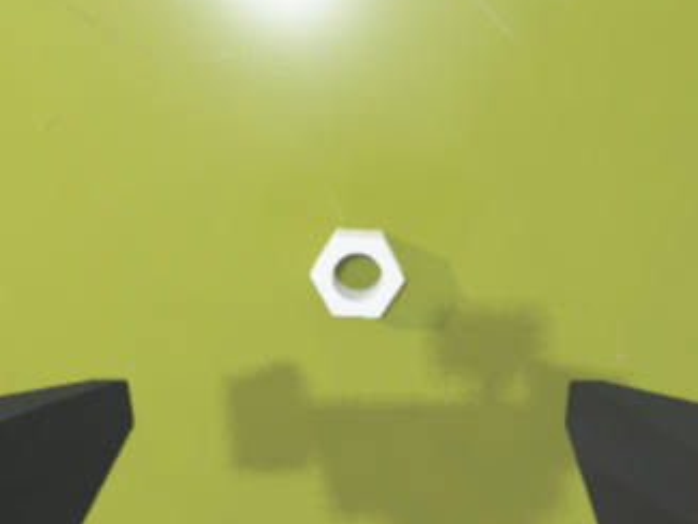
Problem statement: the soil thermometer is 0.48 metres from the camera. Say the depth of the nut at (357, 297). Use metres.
Approx. 0.241 metres
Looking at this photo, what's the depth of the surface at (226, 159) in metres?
Approx. 0.241 metres
